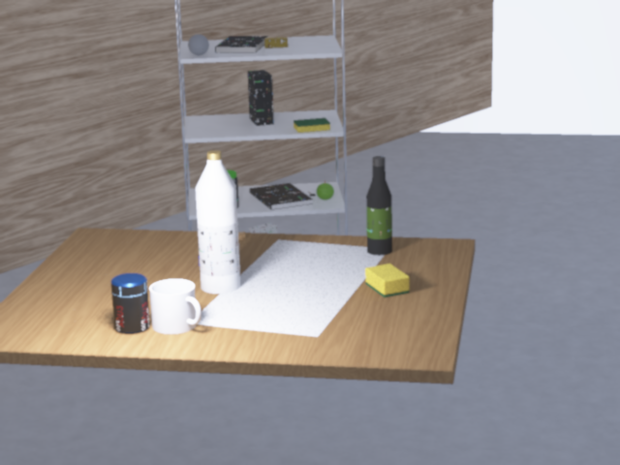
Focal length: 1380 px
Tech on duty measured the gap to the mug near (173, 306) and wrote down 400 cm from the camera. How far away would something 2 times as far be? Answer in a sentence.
That comes to 800 cm.
